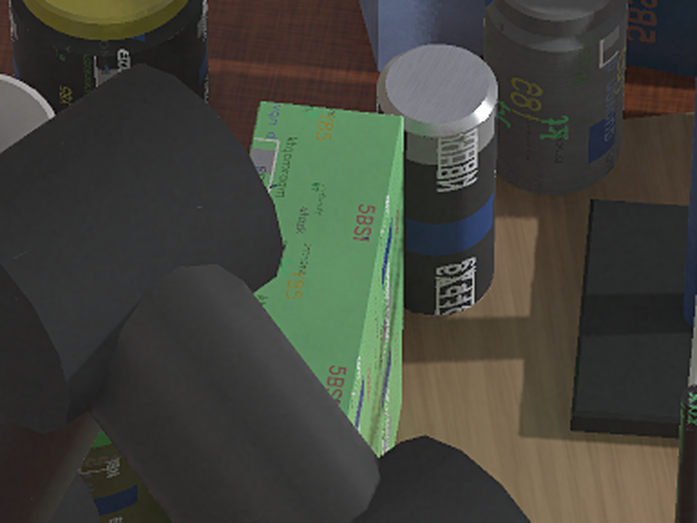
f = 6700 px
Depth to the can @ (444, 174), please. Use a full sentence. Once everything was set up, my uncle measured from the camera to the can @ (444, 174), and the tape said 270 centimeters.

The can @ (444, 174) is at a depth of 270 centimeters.

